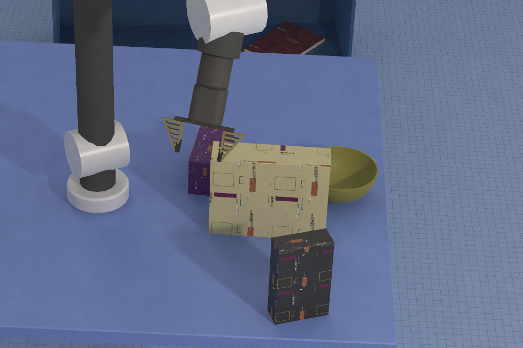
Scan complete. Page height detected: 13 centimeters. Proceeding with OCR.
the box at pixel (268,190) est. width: 22 centimeters.
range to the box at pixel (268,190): 281 centimeters.
